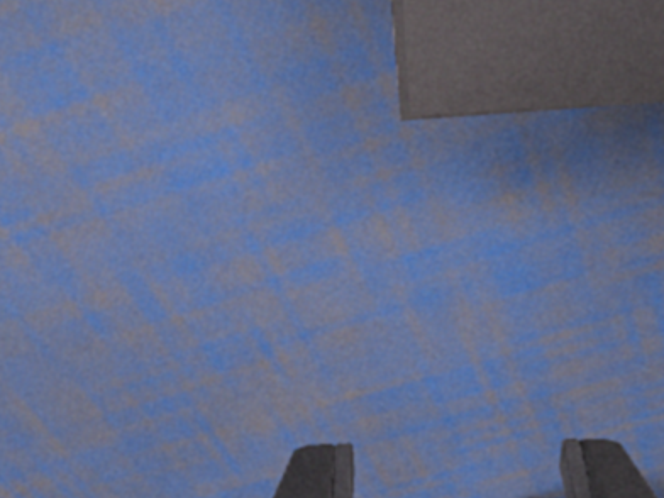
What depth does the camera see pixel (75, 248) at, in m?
around 0.141m
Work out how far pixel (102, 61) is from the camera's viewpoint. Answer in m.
around 0.121m
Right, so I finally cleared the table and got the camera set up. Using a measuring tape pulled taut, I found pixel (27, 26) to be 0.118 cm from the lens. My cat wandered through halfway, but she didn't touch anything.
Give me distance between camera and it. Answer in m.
I think there's been a mix-up: it looks like 0.118m, not 0.118 cm.
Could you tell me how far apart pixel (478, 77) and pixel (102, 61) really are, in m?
around 0.059m
